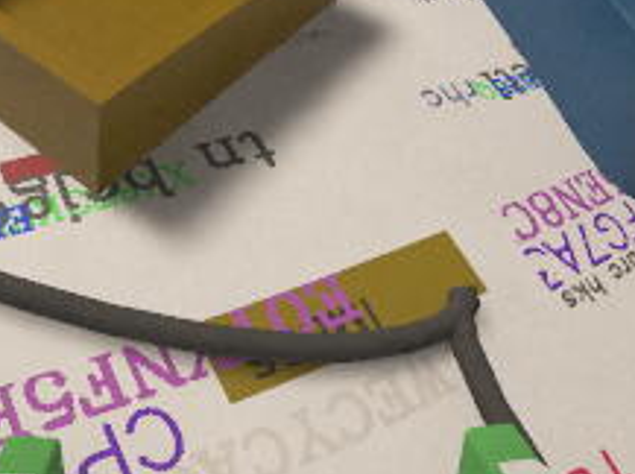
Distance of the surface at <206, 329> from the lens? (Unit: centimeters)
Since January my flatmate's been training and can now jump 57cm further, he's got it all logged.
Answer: 13.7
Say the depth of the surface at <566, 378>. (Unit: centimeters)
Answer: 16
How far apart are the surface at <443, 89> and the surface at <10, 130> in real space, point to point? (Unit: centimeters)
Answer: 12.2
